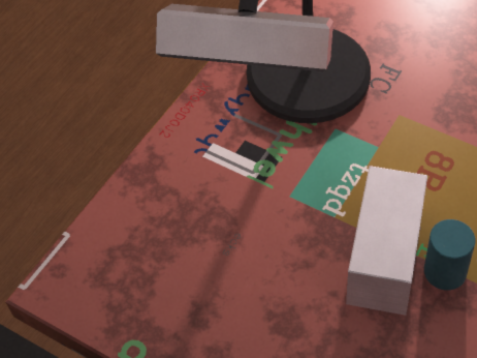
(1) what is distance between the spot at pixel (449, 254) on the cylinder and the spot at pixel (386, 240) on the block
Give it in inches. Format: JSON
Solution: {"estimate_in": 1.9}
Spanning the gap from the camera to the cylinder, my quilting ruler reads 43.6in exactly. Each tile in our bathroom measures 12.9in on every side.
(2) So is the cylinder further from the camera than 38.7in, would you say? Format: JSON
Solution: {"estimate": true}
